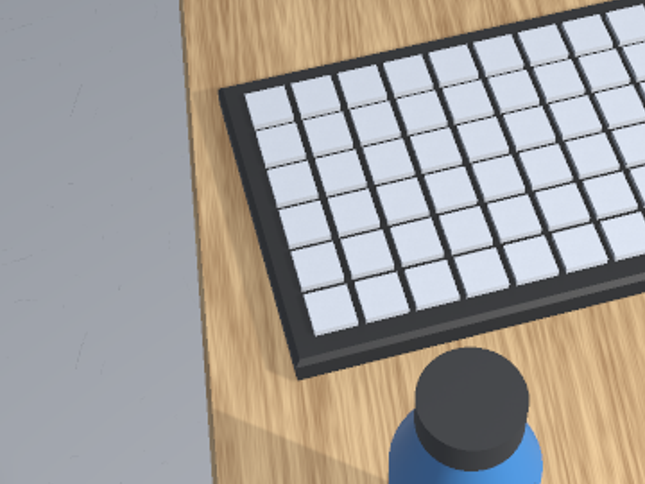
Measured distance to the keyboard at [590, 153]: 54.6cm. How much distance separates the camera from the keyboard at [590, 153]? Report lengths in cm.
From what you told me, 54.6cm.

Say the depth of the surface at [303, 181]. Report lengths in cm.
The depth is 54.4cm.

